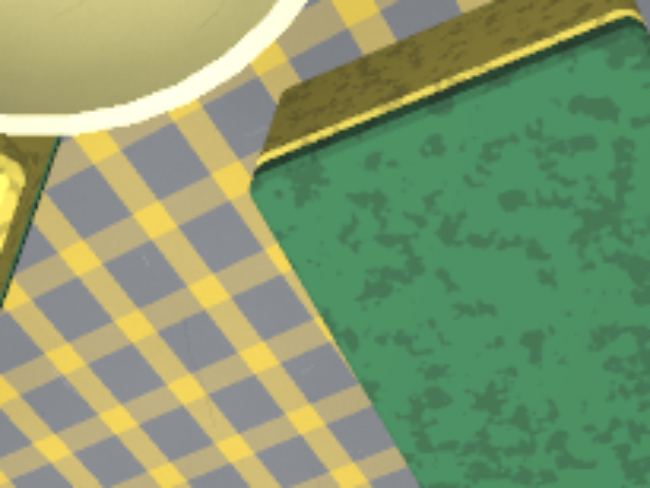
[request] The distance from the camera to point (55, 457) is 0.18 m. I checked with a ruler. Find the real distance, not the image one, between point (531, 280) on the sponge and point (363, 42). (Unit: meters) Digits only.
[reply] 0.038
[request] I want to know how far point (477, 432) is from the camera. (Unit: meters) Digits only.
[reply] 0.135
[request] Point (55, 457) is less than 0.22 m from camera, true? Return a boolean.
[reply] True
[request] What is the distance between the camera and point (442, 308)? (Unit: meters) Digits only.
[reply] 0.126
